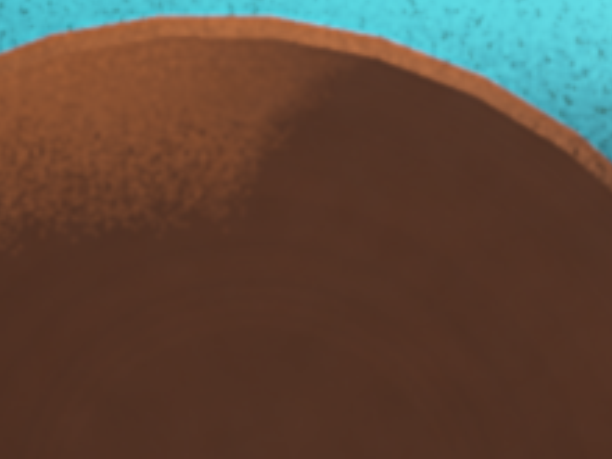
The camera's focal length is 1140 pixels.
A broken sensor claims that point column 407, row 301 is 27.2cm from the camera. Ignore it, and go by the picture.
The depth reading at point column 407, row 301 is 21.2cm.
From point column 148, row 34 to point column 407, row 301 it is 7.4cm.
